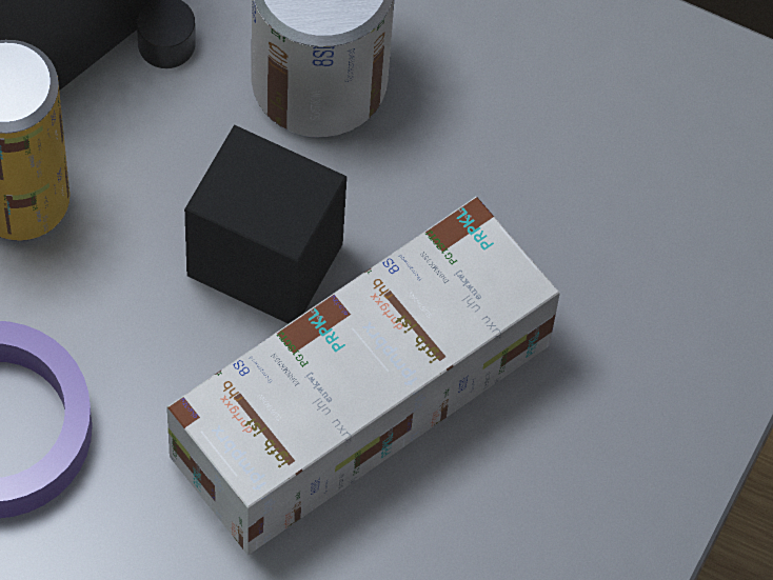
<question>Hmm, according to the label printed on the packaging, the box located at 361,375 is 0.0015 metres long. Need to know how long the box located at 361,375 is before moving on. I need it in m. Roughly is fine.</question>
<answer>I think there's been a mix-up: it looks like 0.2 metres, not 0.0015 metres.</answer>
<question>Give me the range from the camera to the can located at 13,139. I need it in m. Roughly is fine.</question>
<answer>1.7 metres.</answer>
